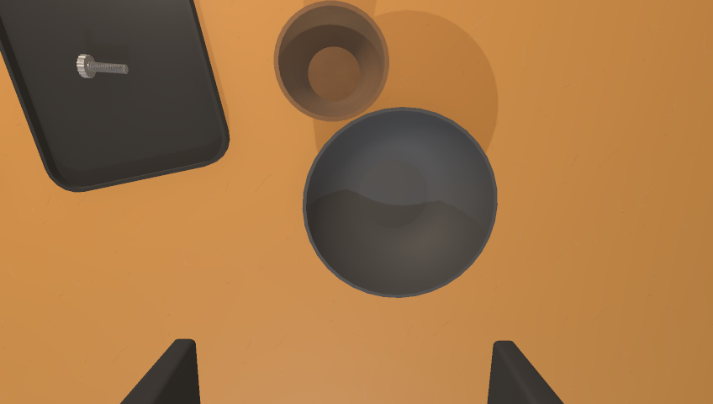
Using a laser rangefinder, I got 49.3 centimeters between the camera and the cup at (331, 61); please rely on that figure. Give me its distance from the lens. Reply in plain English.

I'll go with the given 49.3 centimeters.

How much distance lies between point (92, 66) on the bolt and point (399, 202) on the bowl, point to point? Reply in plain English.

Straight line: 38.4 centimeters.

